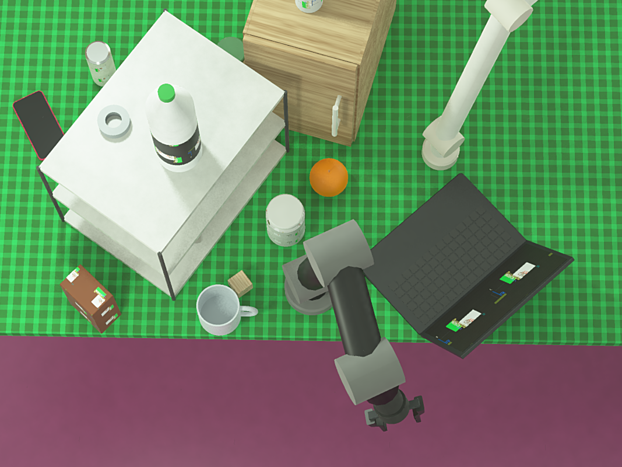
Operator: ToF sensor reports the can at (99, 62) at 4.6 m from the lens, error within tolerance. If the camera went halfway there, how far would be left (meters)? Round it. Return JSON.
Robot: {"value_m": 2.3}
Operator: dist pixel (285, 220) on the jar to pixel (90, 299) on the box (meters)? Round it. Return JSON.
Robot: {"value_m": 0.5}
